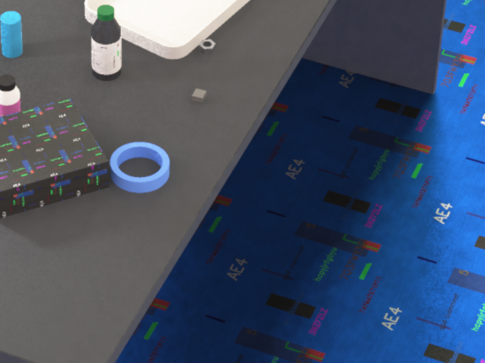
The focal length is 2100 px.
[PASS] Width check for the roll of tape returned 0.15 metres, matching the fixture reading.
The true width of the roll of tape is 0.15 metres.
